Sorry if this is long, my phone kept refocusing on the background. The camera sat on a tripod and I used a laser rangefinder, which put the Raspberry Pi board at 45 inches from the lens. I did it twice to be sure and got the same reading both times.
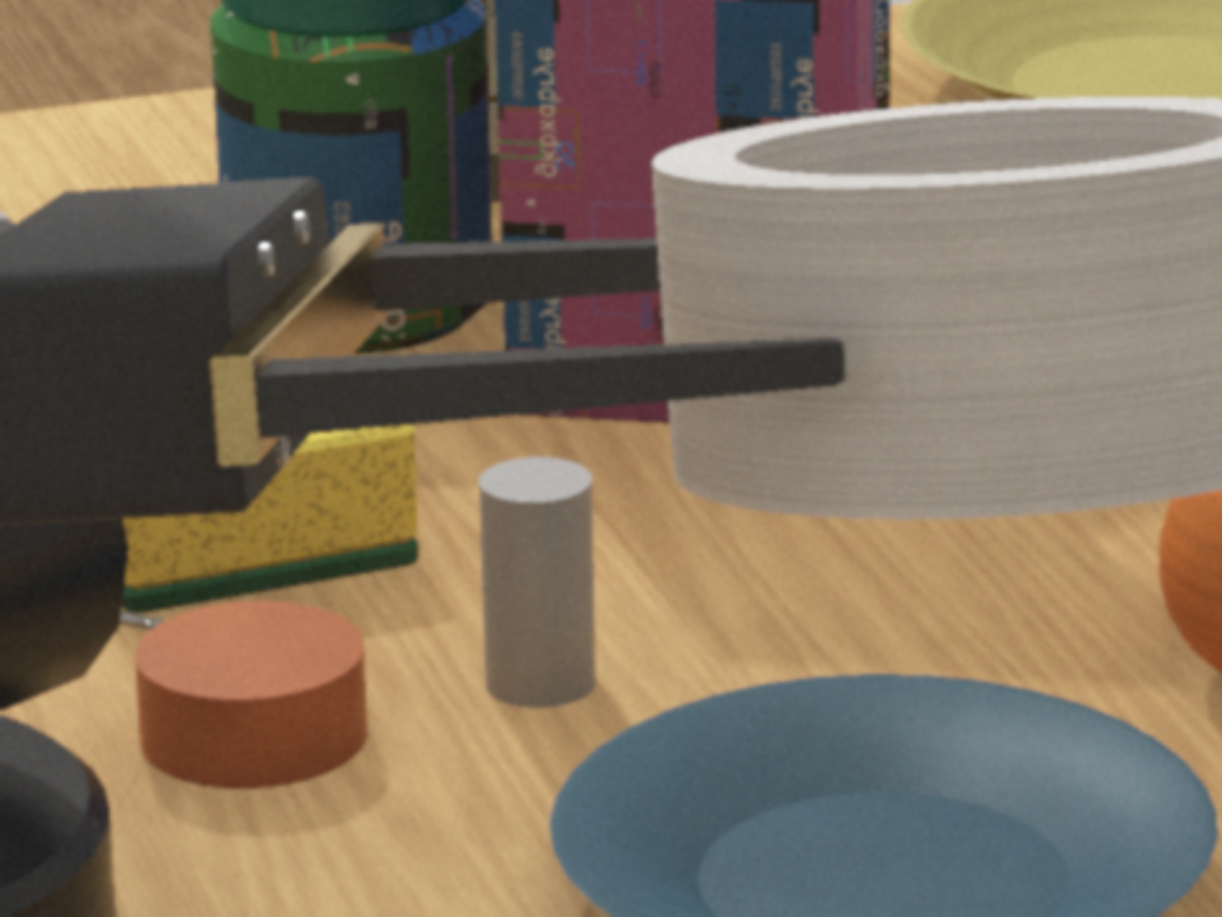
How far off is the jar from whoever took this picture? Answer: 53.7 inches.
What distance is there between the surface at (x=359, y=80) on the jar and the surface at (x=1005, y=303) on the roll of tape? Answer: 25.3 inches.
